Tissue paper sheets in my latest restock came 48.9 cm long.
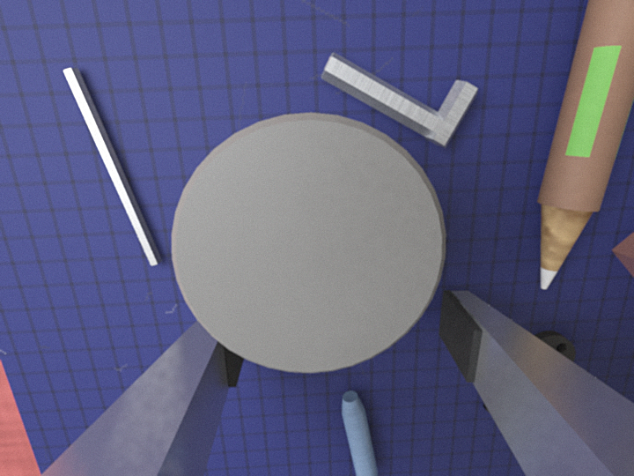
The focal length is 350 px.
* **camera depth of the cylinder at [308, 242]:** 6 cm
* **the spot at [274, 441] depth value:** 13.9 cm
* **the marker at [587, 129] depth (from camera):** 9.5 cm
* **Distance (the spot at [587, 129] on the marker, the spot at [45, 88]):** 15 cm
